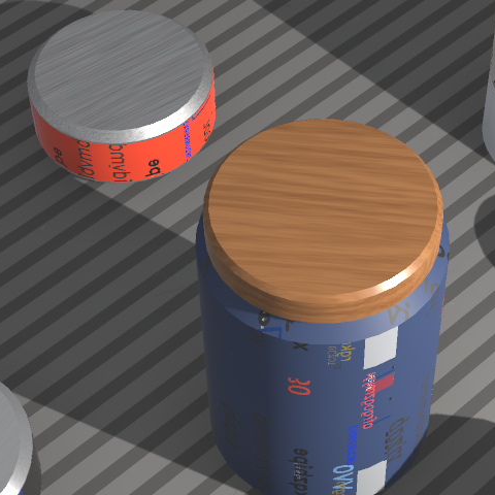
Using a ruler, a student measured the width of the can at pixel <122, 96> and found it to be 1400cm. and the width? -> 1400cm can't be right. It looks like about 8.3cm.
